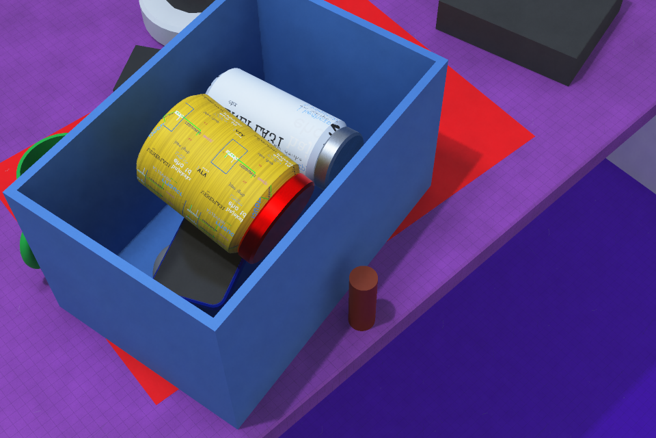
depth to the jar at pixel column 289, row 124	76 centimeters.
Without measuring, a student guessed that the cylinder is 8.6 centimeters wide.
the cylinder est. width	2.2 centimeters.
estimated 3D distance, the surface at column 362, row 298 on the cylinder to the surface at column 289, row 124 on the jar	15.4 centimeters.
